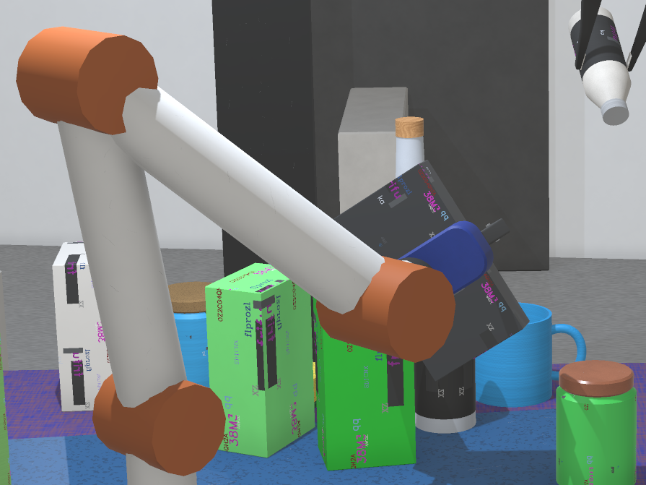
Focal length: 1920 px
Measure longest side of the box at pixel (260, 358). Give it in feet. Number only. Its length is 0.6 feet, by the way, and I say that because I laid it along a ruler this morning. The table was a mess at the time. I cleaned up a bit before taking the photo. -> 0.6
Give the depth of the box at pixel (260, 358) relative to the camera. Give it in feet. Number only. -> 5.7
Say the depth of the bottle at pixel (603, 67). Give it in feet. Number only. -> 6.7
